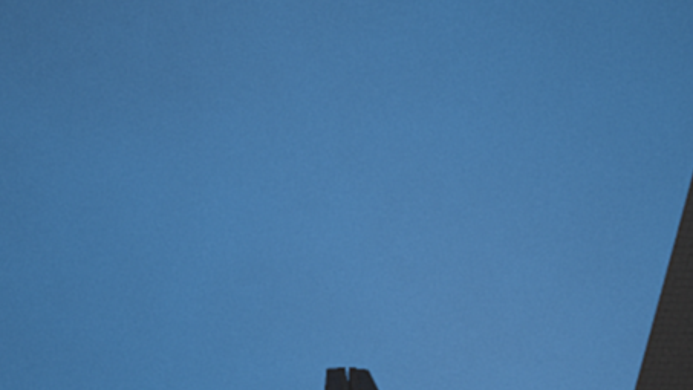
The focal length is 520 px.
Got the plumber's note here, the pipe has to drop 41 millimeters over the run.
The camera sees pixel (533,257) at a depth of 226 millimeters.
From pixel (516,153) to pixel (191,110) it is 126 millimeters.
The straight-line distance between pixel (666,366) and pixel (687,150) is 1379 millimeters.
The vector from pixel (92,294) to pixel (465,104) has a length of 165 millimeters.
